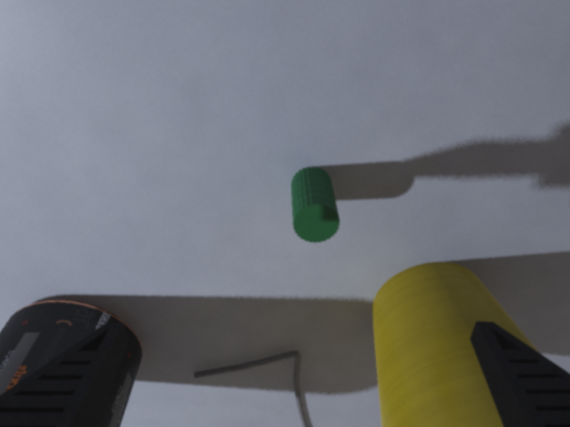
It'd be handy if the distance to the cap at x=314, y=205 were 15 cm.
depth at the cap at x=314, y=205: 14 cm
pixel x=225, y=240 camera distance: 18 cm
